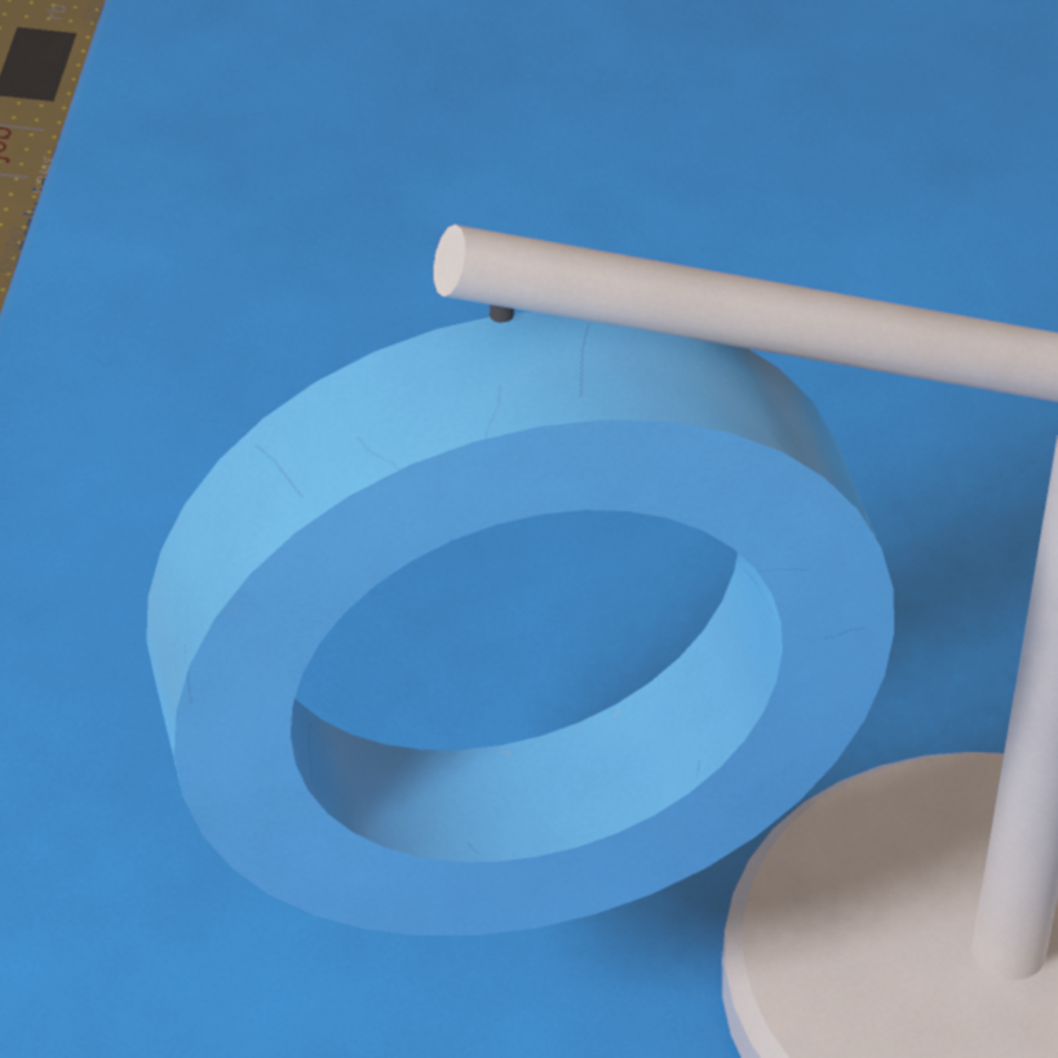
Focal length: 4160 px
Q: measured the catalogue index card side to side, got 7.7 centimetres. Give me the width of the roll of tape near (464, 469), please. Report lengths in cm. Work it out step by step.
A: Depth ≈ 61.6 cm
Opposite edges: (161, 707), (875, 535)
Span in the image = sqrt((875 - 161)^2 + (707 - 535)^2) = 734 px
True span = depth * span in the image / focal length = 61.6 * 734 / 4160 = 10.9 cm
